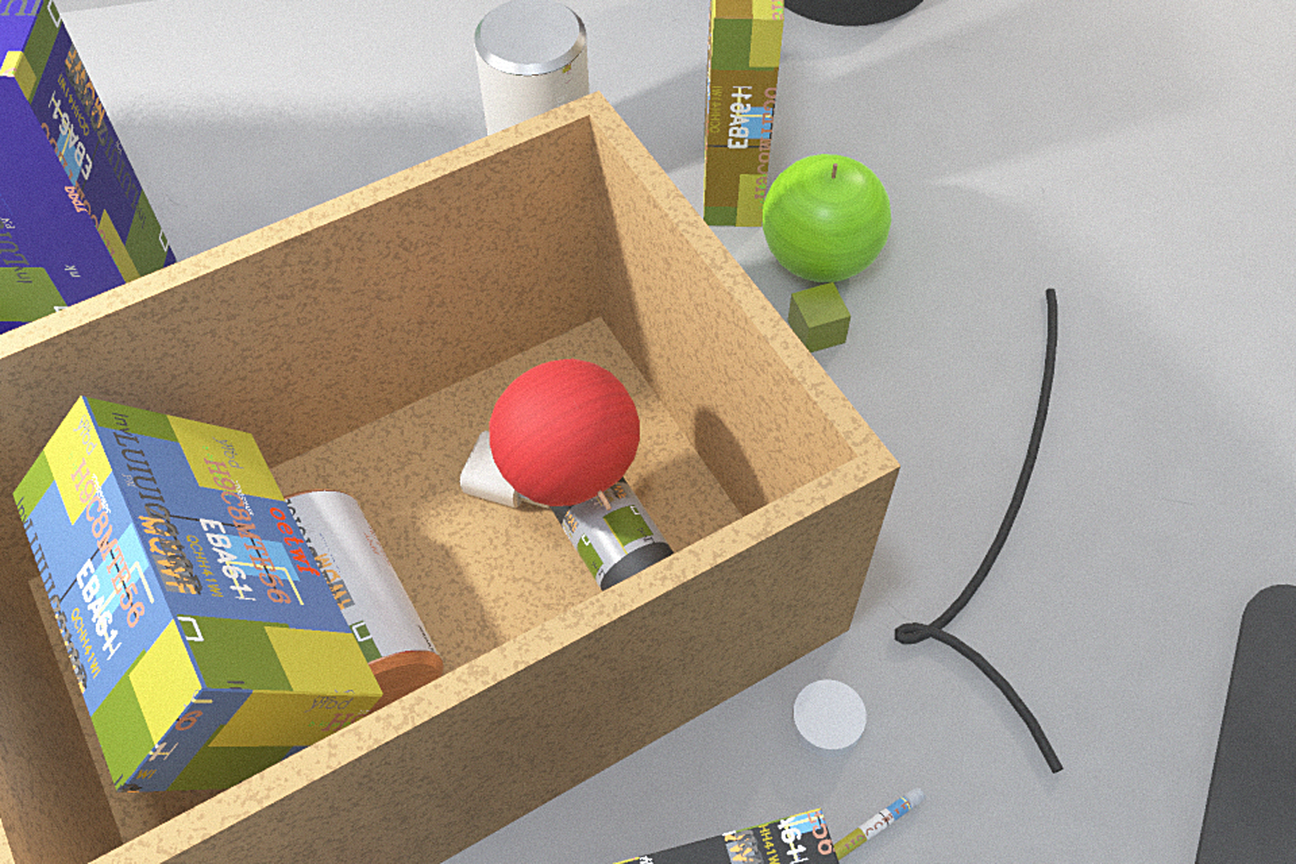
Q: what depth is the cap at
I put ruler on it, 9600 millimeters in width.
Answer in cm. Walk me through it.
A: 9600 millimeters can't be right, so I'll go by the picture.
True size ~ 3.6 cm
Edge pixels: (795, 702), (860, 734)
Size in pixels = sqrt((860 - 795)**2 + (734 - 702)**2) = 72 px
Focal length ~ 1300 px
Distance from the camera = focal length * true size / size in pixels = 1300 * 3.6 / 72 = 65.0 cm
